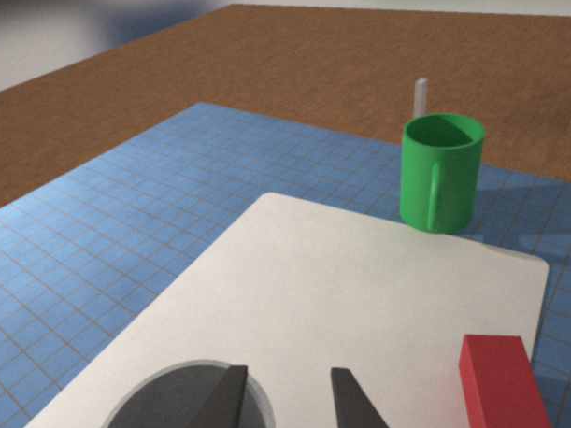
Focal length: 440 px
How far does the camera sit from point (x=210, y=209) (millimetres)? Approx. 492 millimetres
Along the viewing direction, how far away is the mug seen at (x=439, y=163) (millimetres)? Approx. 363 millimetres
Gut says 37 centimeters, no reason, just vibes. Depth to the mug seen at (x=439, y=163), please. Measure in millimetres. Approx. 363 millimetres
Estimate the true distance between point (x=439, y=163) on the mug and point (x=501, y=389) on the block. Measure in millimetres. Approx. 182 millimetres
